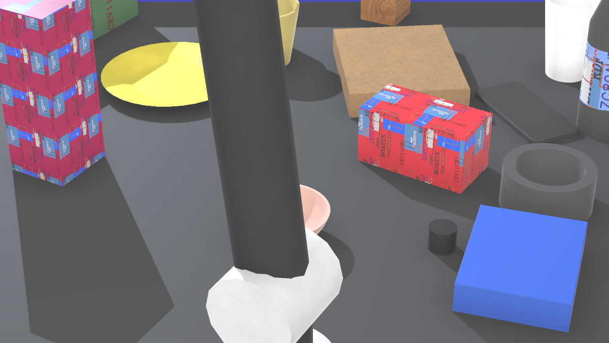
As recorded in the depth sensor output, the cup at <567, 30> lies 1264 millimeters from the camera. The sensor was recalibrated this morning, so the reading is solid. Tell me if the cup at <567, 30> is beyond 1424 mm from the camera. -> No.
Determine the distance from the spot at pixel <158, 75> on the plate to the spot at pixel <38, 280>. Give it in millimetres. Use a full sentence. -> The distance from the spot at pixel <158, 75> on the plate to the spot at pixel <38, 280> is 372 mm.
